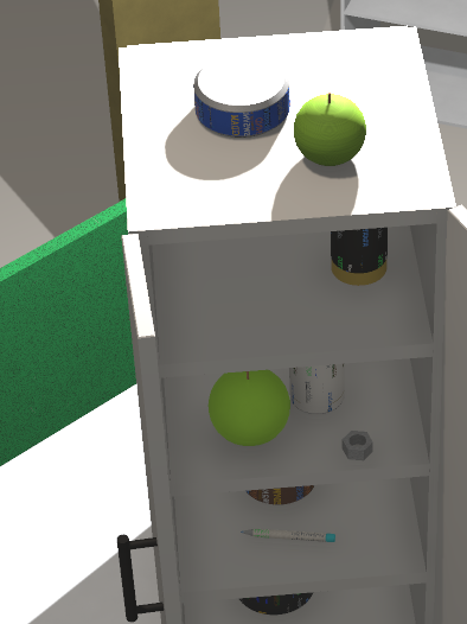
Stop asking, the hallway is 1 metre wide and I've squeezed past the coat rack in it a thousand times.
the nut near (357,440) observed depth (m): 2.1
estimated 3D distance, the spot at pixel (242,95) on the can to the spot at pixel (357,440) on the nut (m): 0.4
